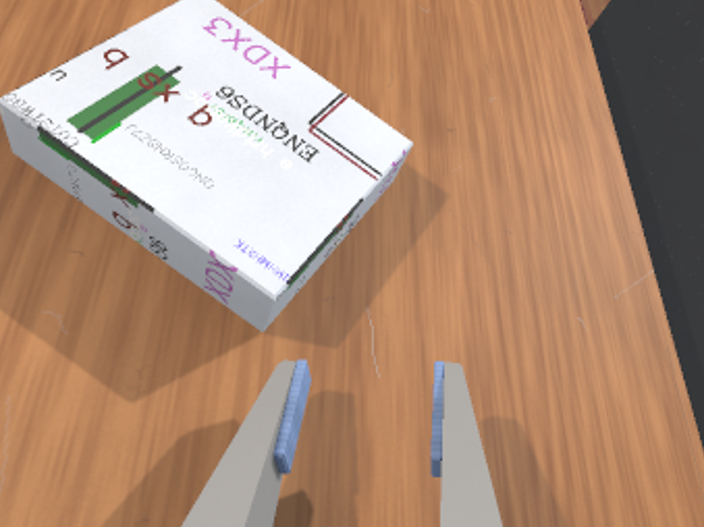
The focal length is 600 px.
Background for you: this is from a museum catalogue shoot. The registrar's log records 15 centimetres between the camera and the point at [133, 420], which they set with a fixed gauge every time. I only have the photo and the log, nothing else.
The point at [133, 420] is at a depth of 15 centimetres.
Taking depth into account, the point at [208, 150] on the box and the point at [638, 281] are 15.5 centimetres apart.
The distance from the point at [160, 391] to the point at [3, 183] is 6.9 centimetres.
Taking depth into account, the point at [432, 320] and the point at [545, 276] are 4.7 centimetres apart.
